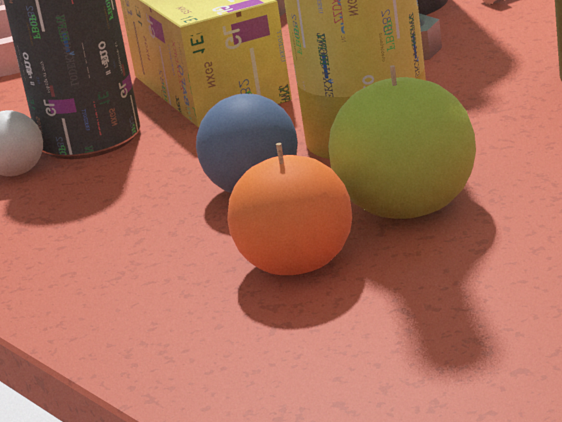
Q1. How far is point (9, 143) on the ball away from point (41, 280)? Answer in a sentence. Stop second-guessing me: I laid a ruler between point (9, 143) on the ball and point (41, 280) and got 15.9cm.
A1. Measured point to point, point (9, 143) on the ball and point (41, 280) are 15.9cm apart.

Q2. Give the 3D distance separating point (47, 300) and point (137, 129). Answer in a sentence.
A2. The straight-line distance between point (47, 300) and point (137, 129) is 23.7cm.

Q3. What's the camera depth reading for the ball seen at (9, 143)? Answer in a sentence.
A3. The depth at the ball seen at (9, 143) is 102cm.

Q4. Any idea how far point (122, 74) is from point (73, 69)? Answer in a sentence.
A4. The segment joining point (122, 74) and point (73, 69) has a length of 4cm.

